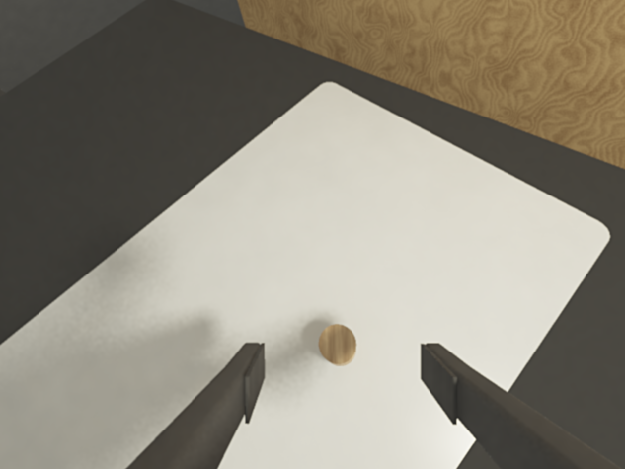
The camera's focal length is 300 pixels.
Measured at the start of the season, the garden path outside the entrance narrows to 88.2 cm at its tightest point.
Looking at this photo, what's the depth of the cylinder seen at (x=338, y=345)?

22.2 cm

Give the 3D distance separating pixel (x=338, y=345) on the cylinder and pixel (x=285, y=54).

42.8 cm

